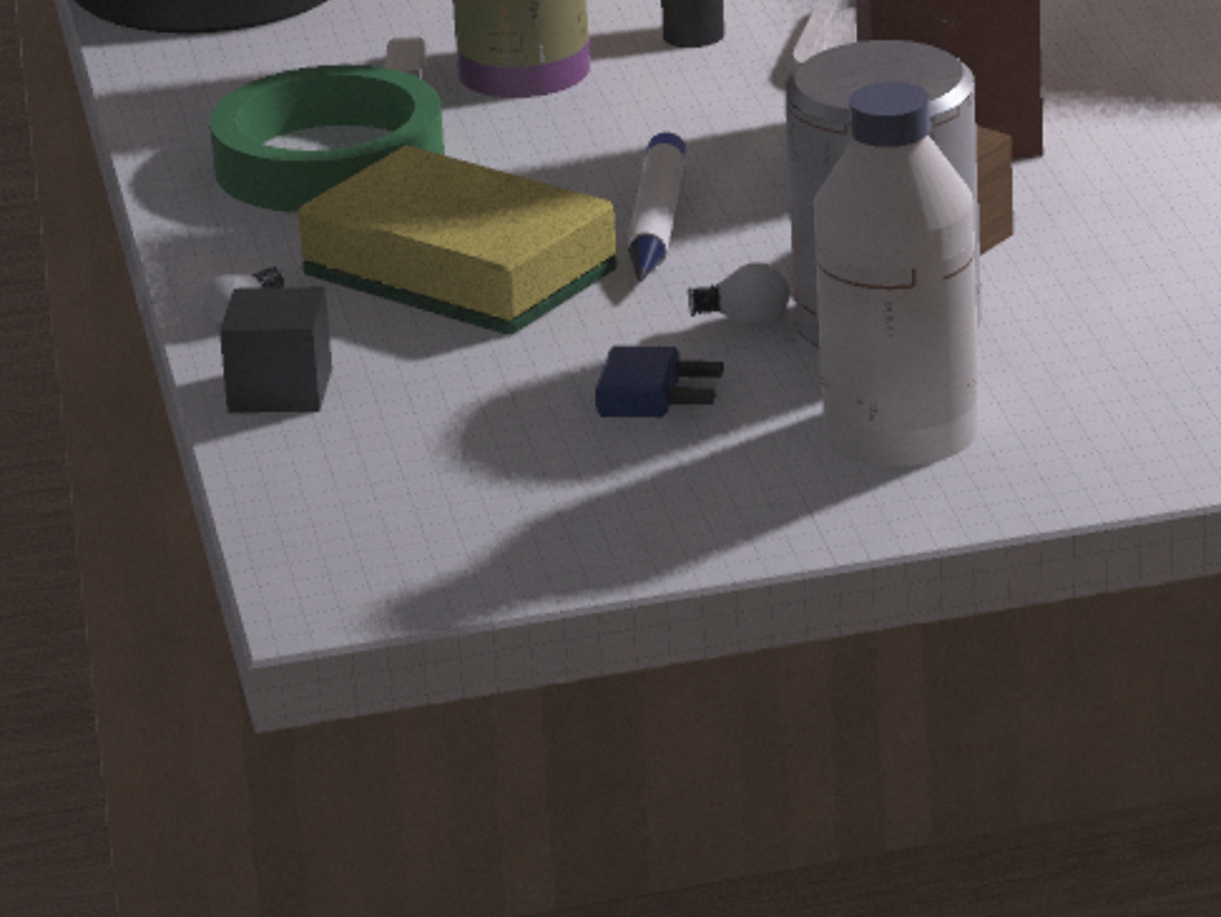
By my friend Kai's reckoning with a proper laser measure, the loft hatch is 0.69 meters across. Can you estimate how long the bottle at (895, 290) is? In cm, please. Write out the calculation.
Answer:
Depth ≈ 193.8 cm
Edge pixels: (889, 83), (902, 465)
Size in pixels = √((902 - 889)² + (465 - 83)²) = 382 px
Focal length ≈ 5180 px
Physical size = depth · size in pixels / focal length = 193.8 · 382 / 5180 = 14.3 cm
